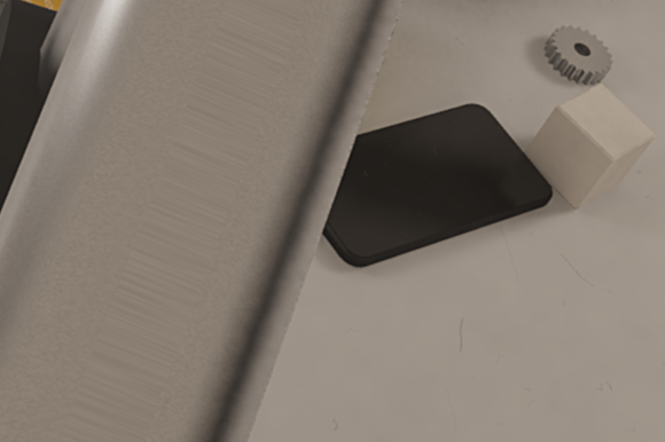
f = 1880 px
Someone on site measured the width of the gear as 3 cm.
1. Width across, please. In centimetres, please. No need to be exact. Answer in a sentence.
I'll go with the given 3 cm.
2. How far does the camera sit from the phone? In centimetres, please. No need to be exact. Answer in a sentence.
That's 75 cm.
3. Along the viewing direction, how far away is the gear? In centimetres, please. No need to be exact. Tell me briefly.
84 cm.
